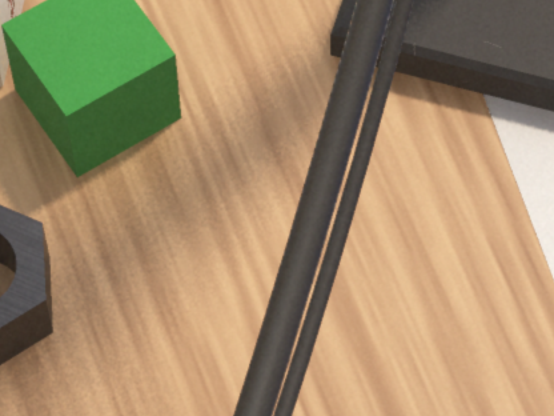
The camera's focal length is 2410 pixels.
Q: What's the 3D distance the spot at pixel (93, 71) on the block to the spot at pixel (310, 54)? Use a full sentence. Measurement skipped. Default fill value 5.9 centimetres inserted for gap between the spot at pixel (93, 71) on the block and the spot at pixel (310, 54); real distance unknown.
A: Measured in 3D, the distance from the spot at pixel (93, 71) on the block to the spot at pixel (310, 54) is 7.1 centimetres.
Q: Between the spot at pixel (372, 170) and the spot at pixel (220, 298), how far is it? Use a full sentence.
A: The spot at pixel (220, 298) and the spot at pixel (372, 170) are 5.6 centimetres apart.
